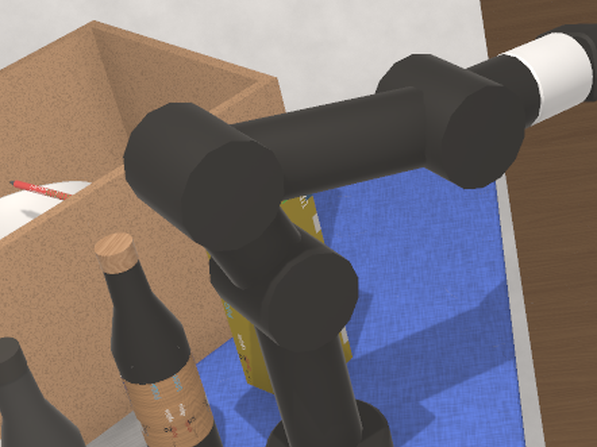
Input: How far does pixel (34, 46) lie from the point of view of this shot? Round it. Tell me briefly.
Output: Around 151cm.
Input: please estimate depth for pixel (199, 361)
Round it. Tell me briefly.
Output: Approximately 122cm.
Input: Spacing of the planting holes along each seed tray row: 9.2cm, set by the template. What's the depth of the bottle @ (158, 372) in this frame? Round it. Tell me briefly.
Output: I'd estimate 102cm.
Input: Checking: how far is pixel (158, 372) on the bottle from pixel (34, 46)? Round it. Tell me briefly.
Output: That's roughly 62cm.
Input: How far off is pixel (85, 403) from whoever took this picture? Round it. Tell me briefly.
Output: 114cm.
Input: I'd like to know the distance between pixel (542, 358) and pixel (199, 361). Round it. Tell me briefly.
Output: Roughly 129cm.
